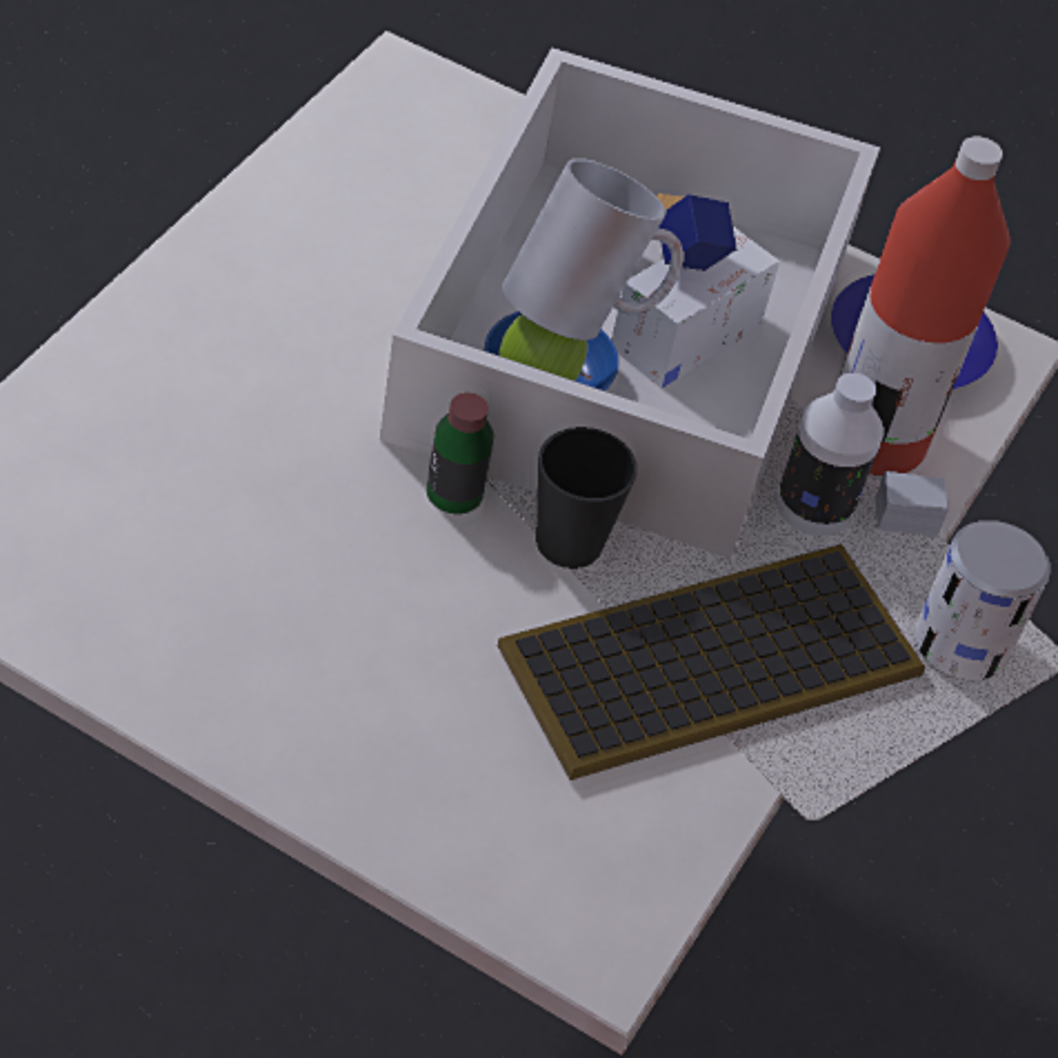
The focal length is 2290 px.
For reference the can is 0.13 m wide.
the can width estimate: 0.13 m
